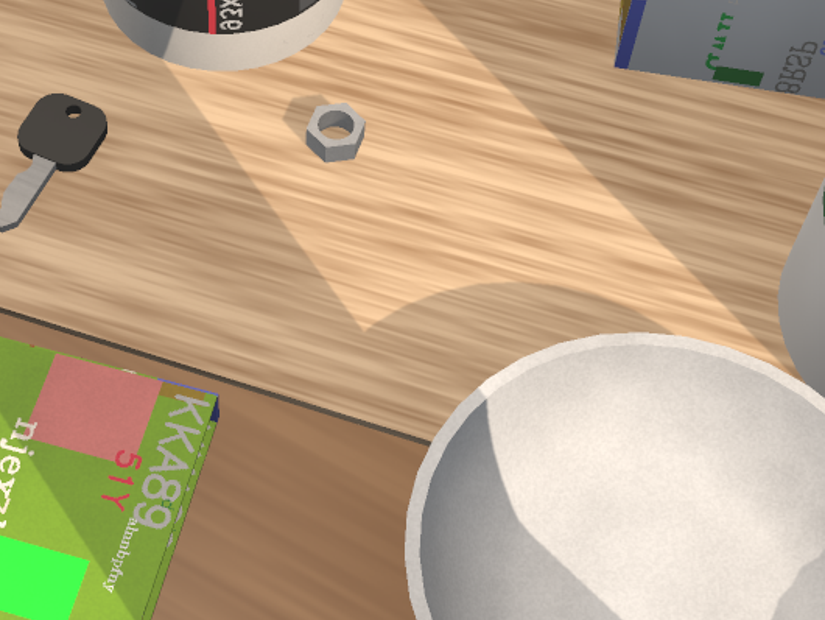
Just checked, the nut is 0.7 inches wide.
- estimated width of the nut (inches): 0.7
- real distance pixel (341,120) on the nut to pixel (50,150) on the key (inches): 3.6
